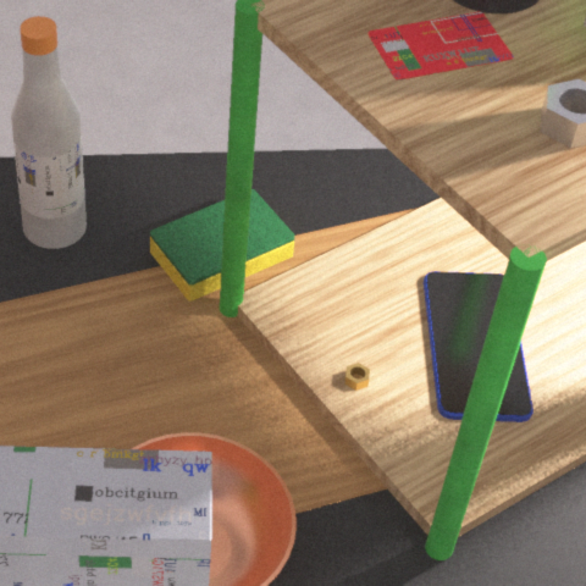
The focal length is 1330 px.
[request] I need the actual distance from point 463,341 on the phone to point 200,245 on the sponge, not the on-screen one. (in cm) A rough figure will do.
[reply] 25
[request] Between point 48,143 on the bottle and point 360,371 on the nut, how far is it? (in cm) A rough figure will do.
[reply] 33
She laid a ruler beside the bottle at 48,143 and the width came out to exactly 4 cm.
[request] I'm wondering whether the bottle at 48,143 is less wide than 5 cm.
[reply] yes
